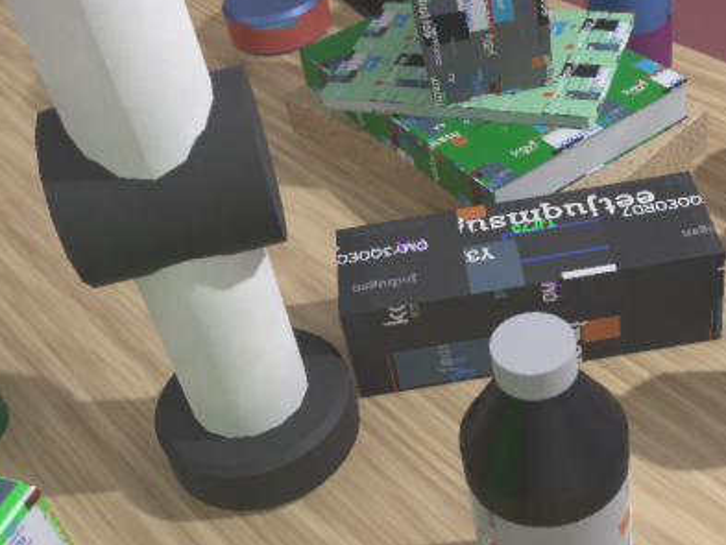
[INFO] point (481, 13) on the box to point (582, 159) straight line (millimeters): 103
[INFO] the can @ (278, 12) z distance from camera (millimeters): 859
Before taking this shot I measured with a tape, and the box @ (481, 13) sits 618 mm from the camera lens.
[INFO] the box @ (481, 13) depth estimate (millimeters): 618
